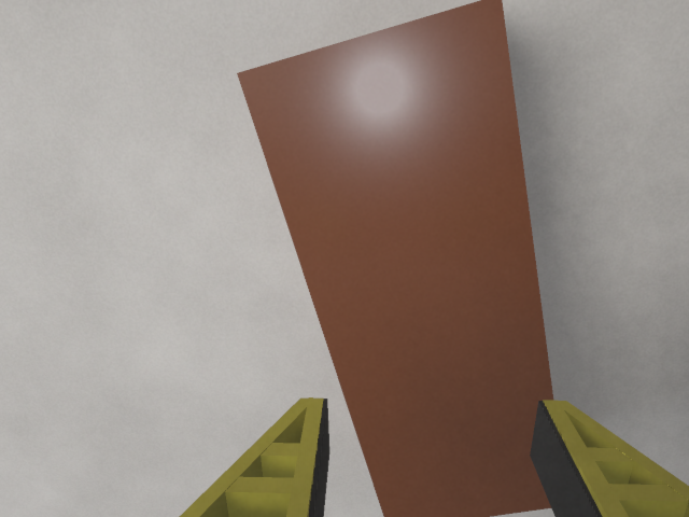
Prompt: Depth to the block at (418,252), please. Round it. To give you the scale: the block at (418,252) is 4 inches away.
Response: 4 inches.

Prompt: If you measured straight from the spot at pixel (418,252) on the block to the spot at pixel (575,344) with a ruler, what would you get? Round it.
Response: I get 3 inches.

